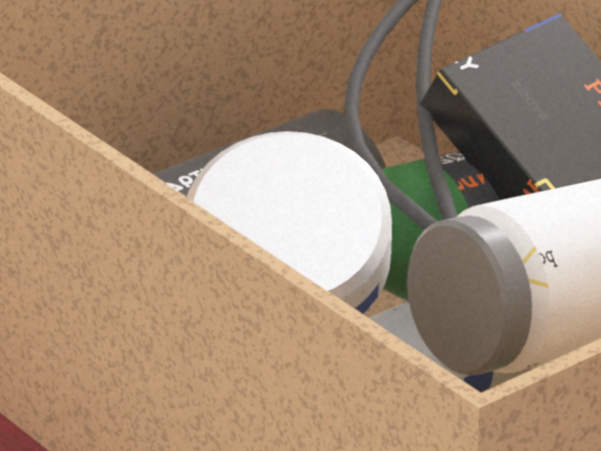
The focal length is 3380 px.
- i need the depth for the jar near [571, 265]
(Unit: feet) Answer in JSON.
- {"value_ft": 4.3}
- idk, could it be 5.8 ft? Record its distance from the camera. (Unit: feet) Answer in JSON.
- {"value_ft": 4.3}
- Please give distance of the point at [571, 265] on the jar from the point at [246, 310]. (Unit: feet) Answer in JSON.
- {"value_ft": 0.4}
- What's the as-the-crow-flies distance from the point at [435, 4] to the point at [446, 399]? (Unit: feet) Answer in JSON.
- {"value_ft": 1.1}
